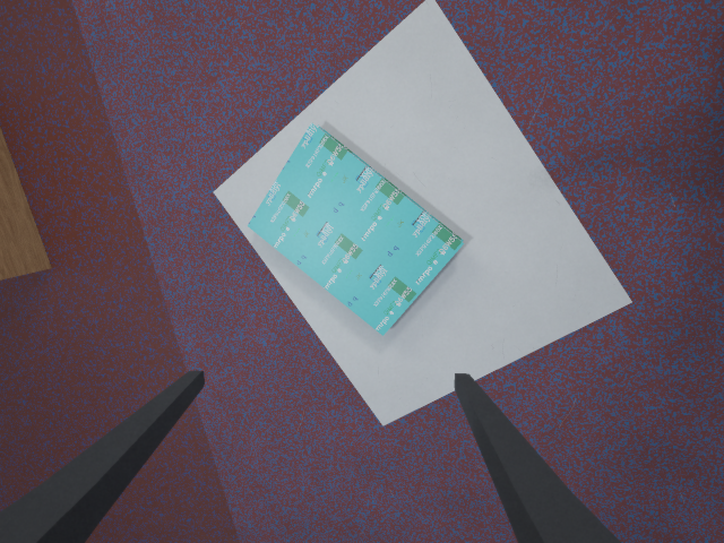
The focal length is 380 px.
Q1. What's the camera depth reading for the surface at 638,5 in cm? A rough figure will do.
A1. 29 cm from the camera.

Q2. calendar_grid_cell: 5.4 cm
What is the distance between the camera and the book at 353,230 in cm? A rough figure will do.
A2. Close to 37 cm.

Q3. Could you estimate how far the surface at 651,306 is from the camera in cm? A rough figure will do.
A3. I'd say 34 cm.

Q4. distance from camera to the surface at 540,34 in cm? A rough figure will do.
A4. It's roughly 31 cm from the lens.

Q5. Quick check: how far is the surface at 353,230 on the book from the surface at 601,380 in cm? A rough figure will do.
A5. Around 28 cm.

